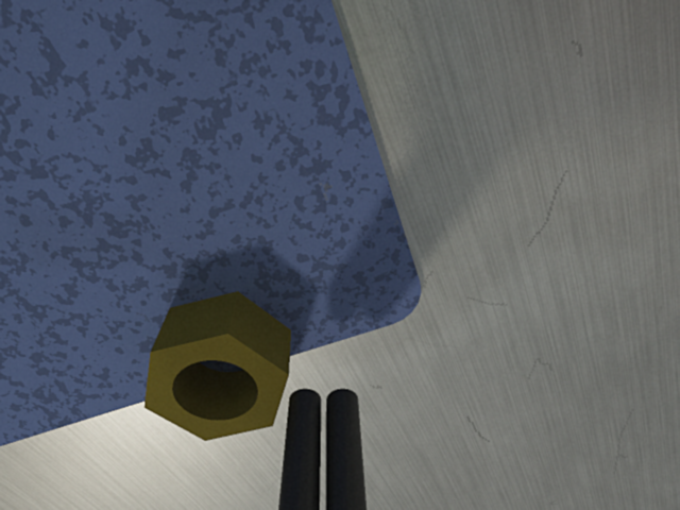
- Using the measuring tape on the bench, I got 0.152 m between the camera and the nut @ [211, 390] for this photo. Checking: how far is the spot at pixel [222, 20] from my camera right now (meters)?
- about 0.106 m
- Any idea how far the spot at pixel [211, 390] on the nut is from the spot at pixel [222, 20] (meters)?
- about 0.11 m
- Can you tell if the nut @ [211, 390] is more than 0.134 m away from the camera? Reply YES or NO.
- YES
